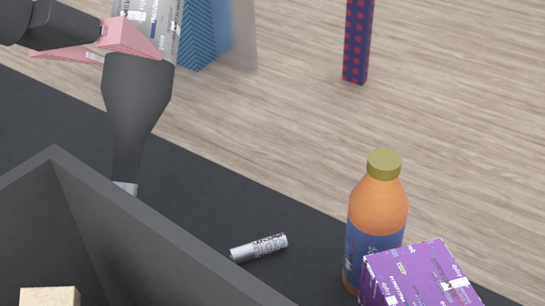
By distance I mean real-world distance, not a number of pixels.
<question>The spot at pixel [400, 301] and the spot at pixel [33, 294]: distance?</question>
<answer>0.246 m</answer>
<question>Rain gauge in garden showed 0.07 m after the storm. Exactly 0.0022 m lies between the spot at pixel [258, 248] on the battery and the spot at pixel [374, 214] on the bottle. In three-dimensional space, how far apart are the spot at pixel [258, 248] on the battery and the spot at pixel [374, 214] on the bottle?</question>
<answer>Roughly 0.168 m. The 0.0022 m figure must have the wrong number or unit.</answer>
